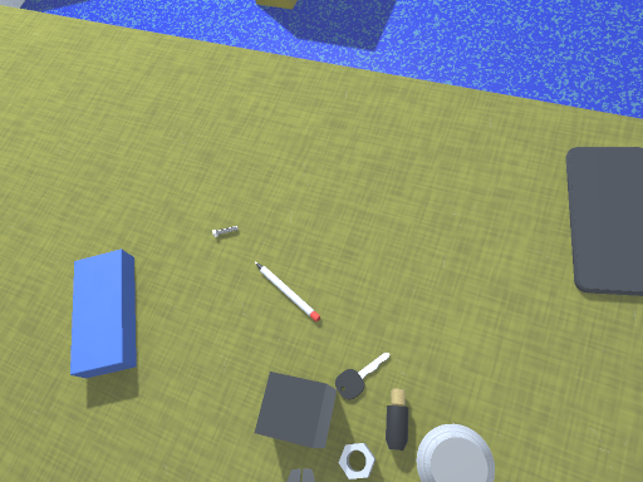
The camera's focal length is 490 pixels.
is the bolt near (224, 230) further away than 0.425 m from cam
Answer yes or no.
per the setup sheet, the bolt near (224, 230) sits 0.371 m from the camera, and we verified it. no
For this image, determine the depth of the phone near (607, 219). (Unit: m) 0.316
